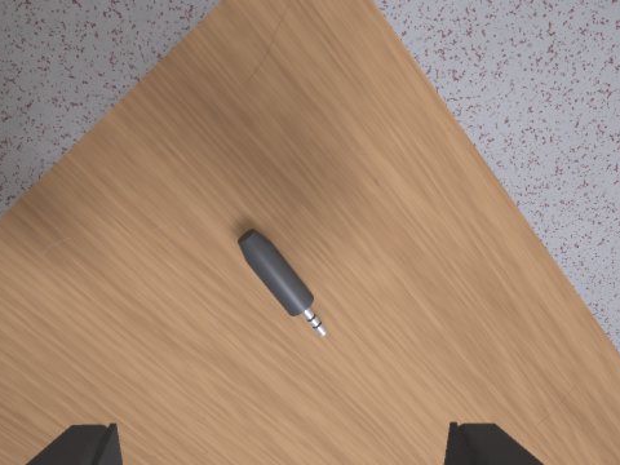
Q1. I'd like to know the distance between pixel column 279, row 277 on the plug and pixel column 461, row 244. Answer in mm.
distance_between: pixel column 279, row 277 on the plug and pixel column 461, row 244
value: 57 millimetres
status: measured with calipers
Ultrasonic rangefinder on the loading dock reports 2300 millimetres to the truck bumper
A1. 57

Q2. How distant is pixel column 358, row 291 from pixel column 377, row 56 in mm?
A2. 70

